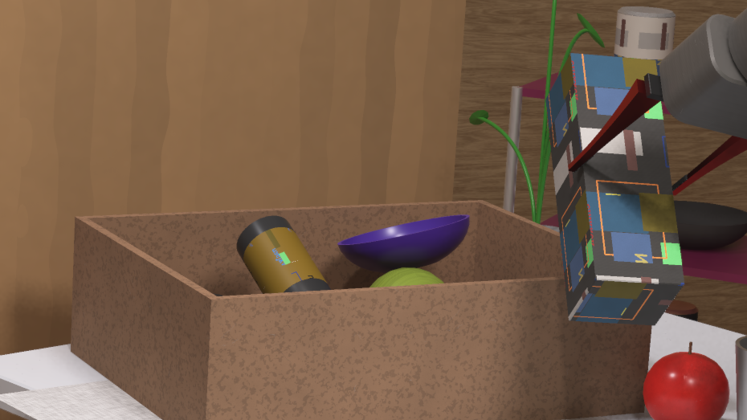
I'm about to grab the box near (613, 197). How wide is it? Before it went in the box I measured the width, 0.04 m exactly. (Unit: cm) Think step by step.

True span: about 4.0 cm (as stated)
So the width is 4.0 cm.
